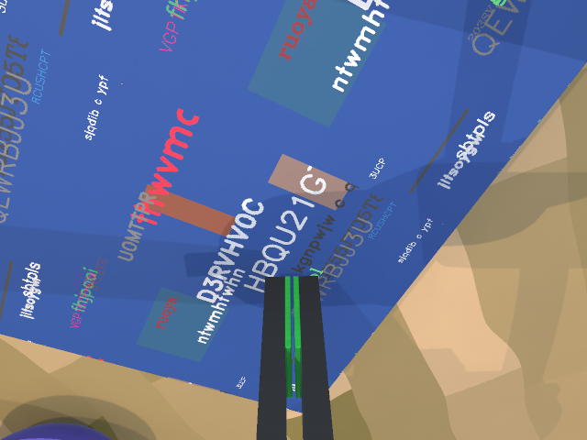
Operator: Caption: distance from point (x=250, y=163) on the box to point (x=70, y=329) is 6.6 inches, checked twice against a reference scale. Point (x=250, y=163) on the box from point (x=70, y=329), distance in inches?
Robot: 6.6 inches
